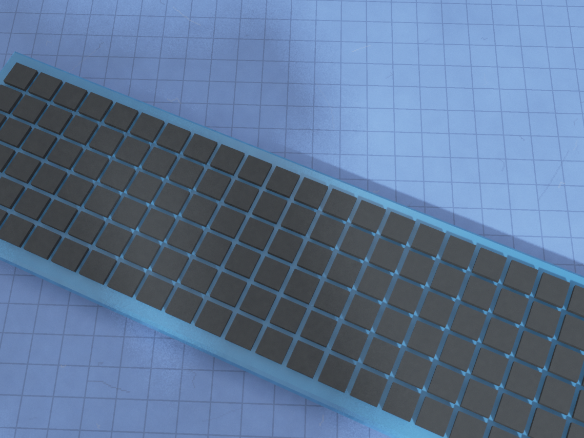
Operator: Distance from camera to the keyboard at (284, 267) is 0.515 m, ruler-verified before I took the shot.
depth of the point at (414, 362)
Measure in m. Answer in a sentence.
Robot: The range from the camera to the point at (414, 362) is 0.488 m.
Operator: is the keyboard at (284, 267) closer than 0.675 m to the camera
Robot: yes
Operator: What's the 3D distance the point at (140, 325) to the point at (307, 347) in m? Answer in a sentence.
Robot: The straight-line distance between the point at (140, 325) and the point at (307, 347) is 0.122 m.
